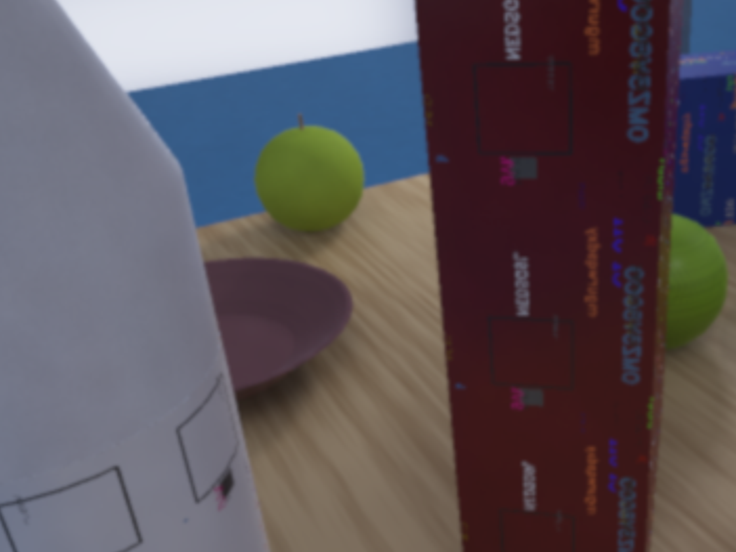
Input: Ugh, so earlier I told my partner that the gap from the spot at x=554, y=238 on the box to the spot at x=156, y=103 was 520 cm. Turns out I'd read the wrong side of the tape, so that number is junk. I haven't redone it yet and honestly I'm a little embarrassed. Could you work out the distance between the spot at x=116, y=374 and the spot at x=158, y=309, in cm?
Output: 1.4 centimeters.
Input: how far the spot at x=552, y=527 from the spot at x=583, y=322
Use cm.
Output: 7.2 centimeters.
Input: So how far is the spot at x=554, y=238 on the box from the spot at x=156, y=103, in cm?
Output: 427.2 centimeters.
